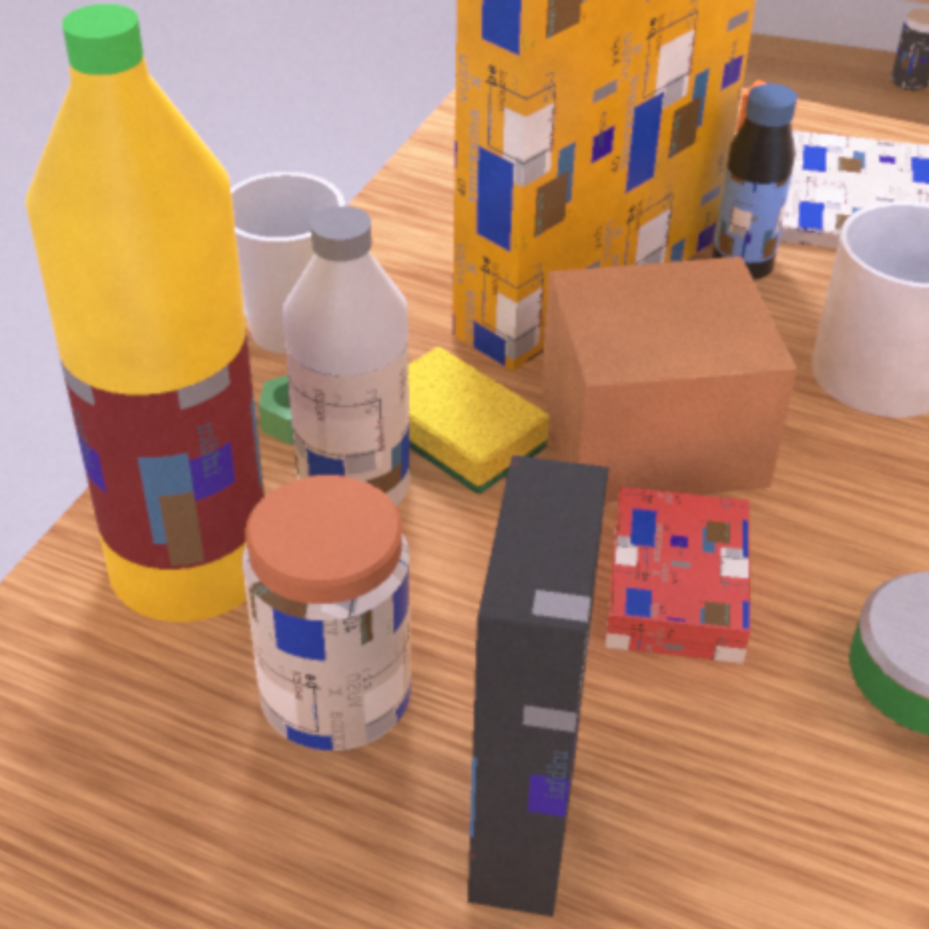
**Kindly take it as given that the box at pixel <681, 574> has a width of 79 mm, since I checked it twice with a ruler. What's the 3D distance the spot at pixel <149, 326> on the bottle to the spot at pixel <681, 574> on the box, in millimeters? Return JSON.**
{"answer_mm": 344}

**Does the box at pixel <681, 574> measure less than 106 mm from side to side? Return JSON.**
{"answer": true}

